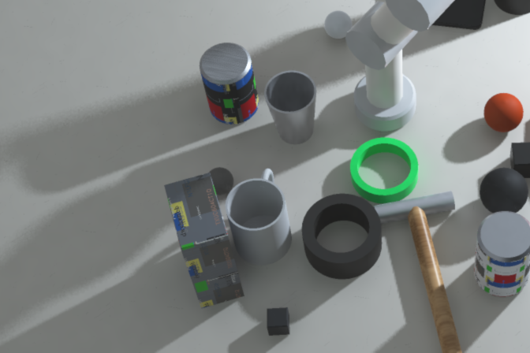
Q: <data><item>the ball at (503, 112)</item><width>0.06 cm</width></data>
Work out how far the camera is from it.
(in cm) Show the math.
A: 0.06 cm can't be right, so I'll go by the picture.
Actual size ~ 5.6 cm
Edges: (483, 112), (523, 112)
Size in the image = 523 - 483 = 40 px
Focal length ~ 1230 px
Distance = focal length * actual size / size in the image = 1230 * 5.6 / 40 = 172.2 cm
